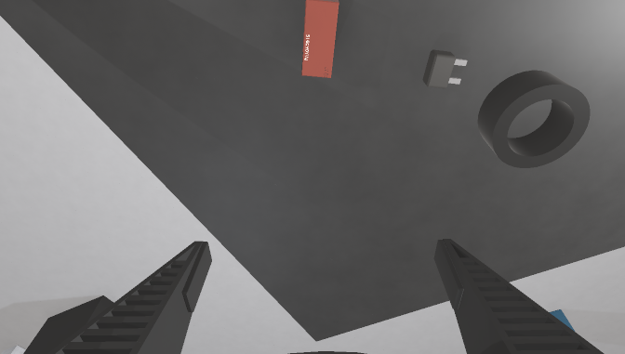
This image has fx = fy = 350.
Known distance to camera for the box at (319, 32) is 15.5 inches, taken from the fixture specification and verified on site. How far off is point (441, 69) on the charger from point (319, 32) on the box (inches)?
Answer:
Straight line: 7 inches.
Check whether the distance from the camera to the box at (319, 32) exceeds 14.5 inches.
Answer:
yes
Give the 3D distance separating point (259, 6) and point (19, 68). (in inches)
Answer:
66.1 inches
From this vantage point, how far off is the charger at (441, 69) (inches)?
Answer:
It's 18.2 inches away.
